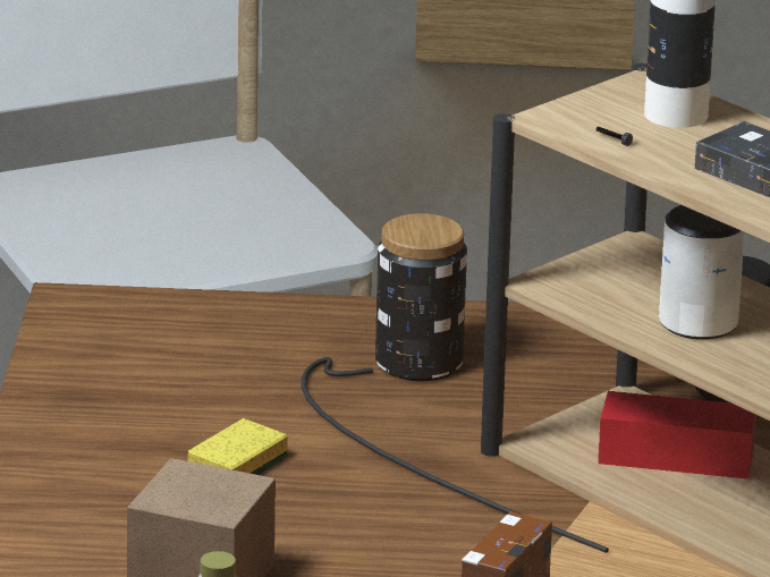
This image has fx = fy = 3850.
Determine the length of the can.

0.11 m

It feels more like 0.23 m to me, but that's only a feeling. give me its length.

0.11 m

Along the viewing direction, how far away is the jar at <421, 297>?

3.81 m

